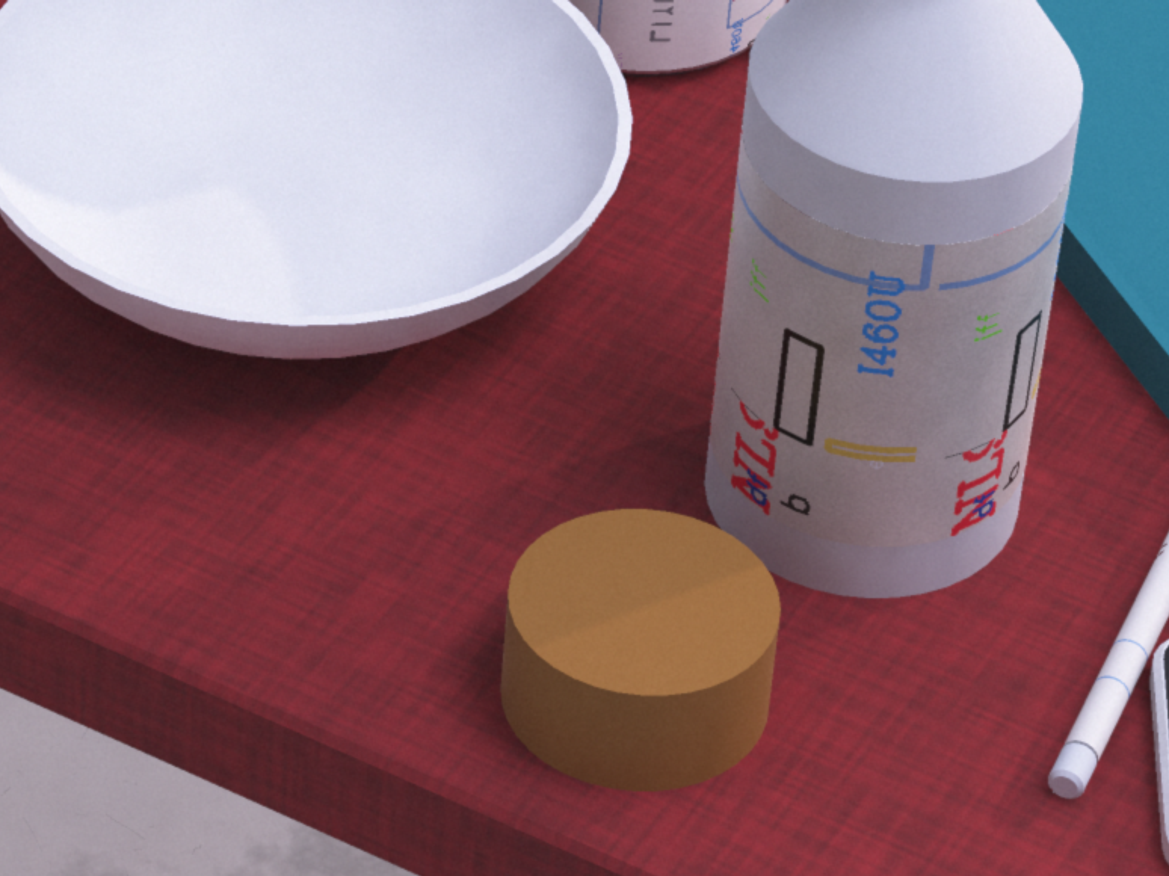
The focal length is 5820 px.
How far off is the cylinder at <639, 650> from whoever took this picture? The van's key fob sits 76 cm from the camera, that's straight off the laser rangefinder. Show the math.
Real span ~ 5.6 cm
Edges: (504, 634), (773, 666)
Span in the image = sqrt((773 - 504)**2 + (666 - 634)**2) = 271 px
Depth = focal length * real span / span in the image = 5820 * 5.6 / 271 = 120.3 cm
